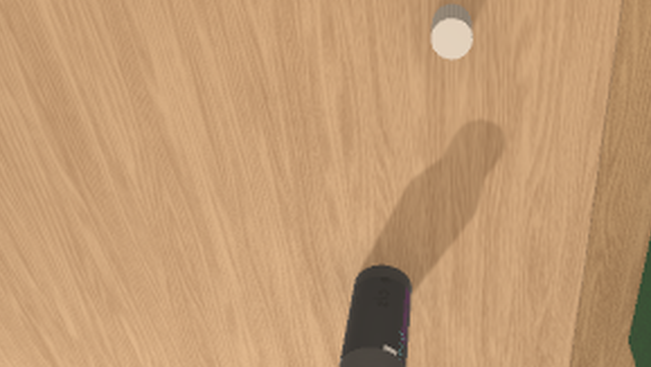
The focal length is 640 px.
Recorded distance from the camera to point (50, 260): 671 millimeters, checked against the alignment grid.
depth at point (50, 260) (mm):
671
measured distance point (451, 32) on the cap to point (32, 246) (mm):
452
